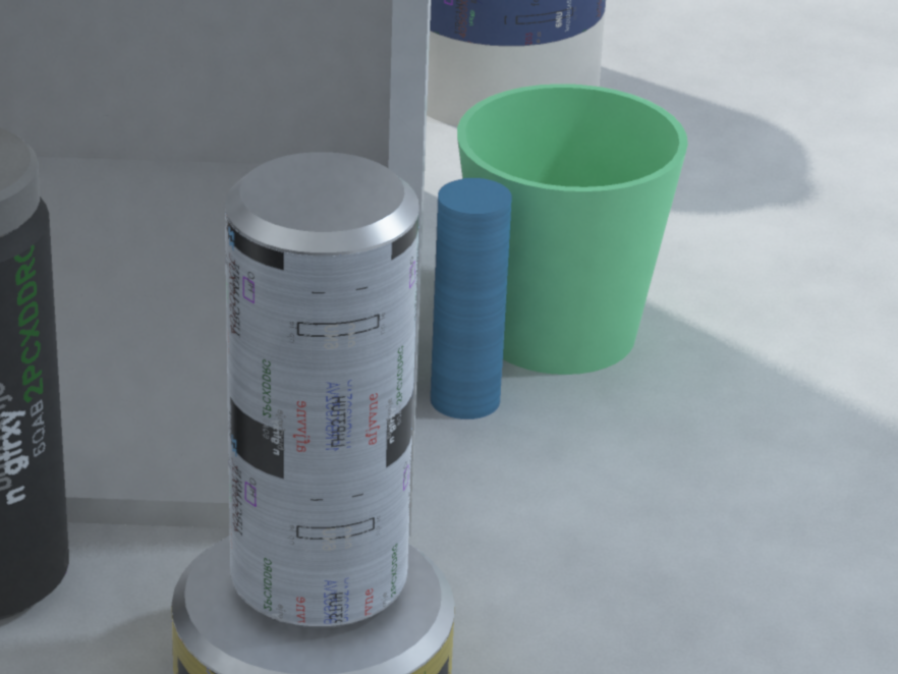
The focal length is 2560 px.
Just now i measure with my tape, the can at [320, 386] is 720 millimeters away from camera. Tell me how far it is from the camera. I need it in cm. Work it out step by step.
Depth = 72.0 cm (from the question)
No estimate is needed, so the answer is 72.0 cm.
